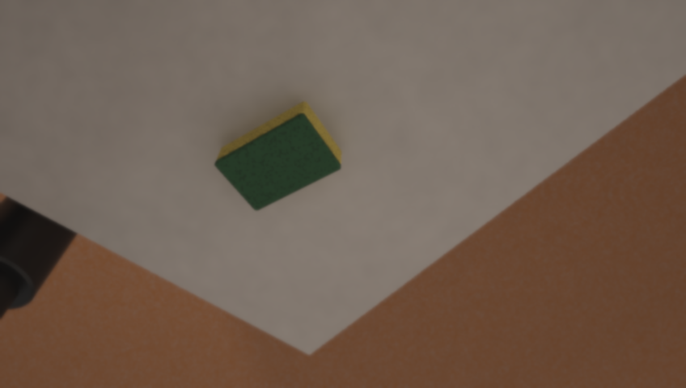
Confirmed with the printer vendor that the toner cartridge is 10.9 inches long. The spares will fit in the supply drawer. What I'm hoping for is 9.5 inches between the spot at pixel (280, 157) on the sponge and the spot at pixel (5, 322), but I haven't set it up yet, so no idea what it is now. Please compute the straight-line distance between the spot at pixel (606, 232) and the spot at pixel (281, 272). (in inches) 52.8 inches
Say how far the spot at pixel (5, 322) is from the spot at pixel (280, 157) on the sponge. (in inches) 77.2 inches
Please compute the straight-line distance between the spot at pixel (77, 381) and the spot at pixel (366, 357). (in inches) 47.5 inches
